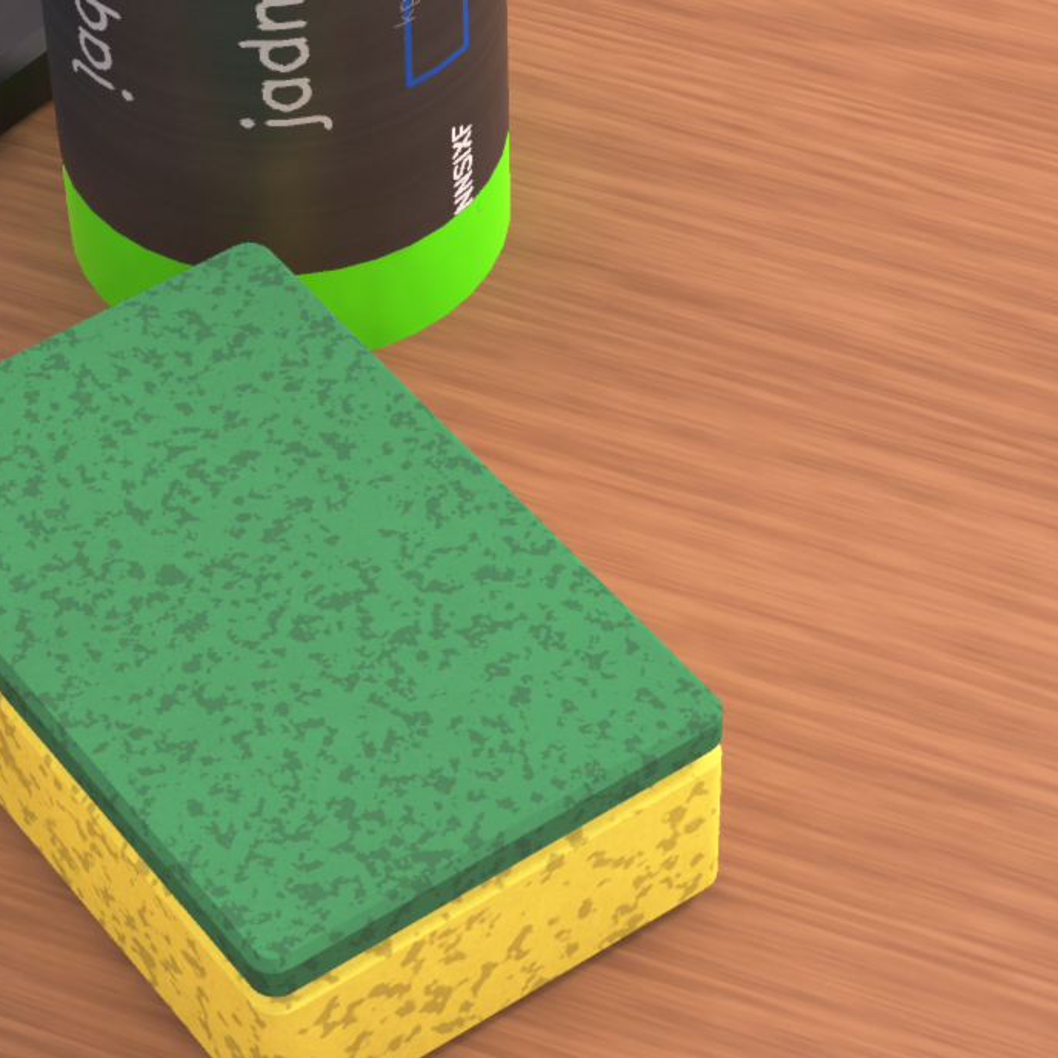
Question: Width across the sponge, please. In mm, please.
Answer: 64 millimeters.

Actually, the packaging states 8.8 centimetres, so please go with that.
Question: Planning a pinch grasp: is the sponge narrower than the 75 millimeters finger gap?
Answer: No.

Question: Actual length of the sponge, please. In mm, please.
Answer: 129 millimeters.

